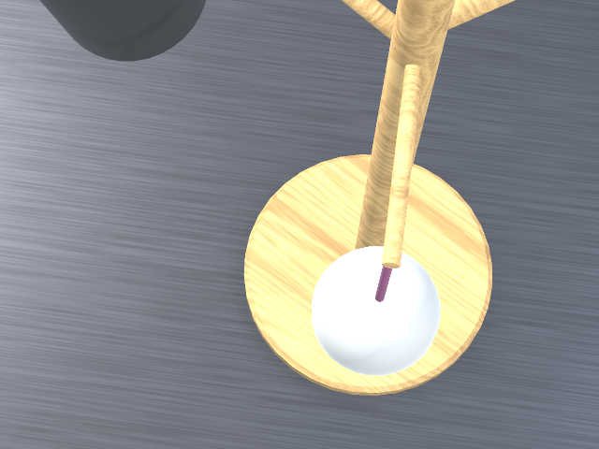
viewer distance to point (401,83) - 554mm
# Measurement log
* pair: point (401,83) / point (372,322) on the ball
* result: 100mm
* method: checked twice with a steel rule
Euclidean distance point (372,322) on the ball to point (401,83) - 100mm
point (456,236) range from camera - 827mm
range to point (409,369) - 801mm
